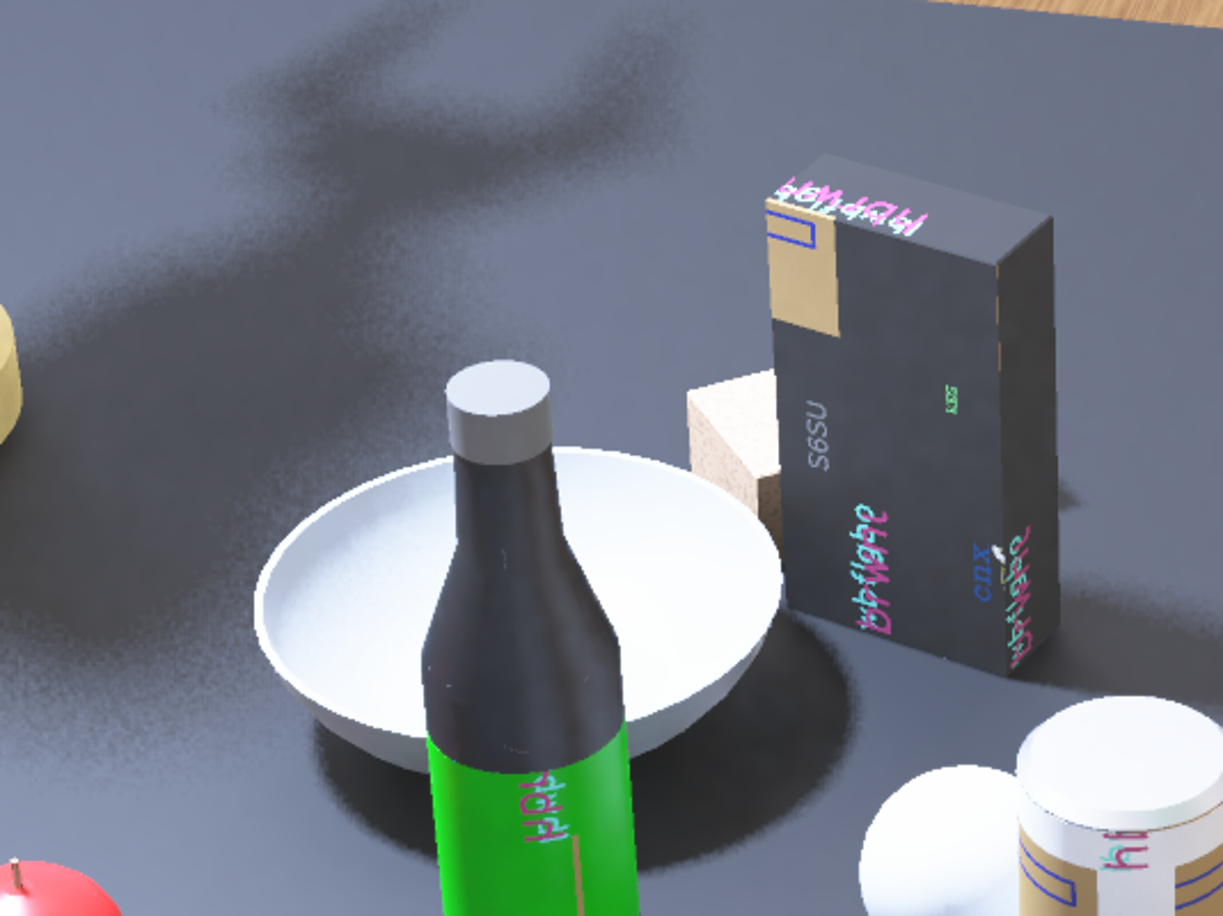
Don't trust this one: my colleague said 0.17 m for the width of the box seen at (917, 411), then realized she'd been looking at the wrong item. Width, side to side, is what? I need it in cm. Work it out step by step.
Depth ≈ 176.8 cm
Edges: (776, 419), (1053, 411)
Span in pixels = sqrt((1053 - 776)^2 + (419 - 411)^2) = 277 px
Focal length ≈ 5250 px
Actual span = depth * span in pixels / focal length = 176.8 * 277 / 5250 = 9.3 cm
